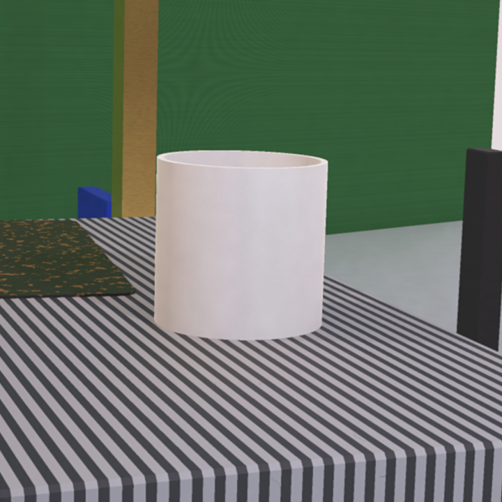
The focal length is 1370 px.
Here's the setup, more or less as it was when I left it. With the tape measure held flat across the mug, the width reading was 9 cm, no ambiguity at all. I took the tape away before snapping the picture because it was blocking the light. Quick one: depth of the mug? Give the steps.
Actual size ≈ 9.0 cm, as given
Endpoints: (155, 243), (324, 247)
Size in the image = sqrt((324 - 155)^2 + (247 - 243)^2) = 169 px
Distance from the camera = focal length * actual size / size in the image = 1370 * 9.0 / 169 = 73.0 cm
